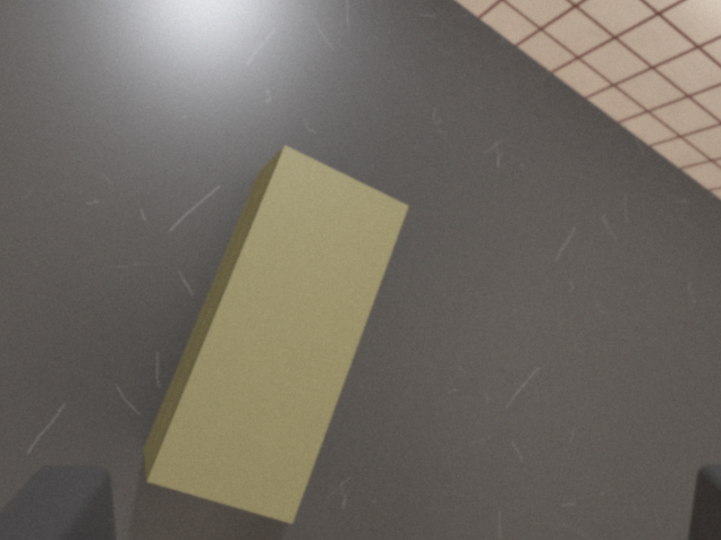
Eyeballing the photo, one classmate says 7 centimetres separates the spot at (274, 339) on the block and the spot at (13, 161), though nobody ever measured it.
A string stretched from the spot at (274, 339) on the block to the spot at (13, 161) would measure 12 centimetres.
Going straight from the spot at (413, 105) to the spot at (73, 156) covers 14 centimetres.
